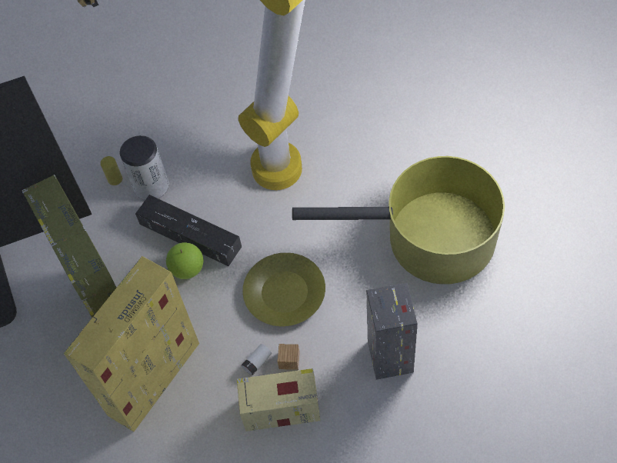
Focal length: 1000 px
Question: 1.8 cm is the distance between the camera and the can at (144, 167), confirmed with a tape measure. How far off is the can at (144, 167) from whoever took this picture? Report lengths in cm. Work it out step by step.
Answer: 1.8 cm can't be right, so I'll go by the picture.
Physical size ≈ 11.8 cm
Opposite edges: (133, 137), (154, 196)
Apparent size = √((154 - 133)² + (196 - 137)²) = 63 px
Depth = focal length · physical size / apparent size = 1000 · 11.8 / 63 = 187.3 cm
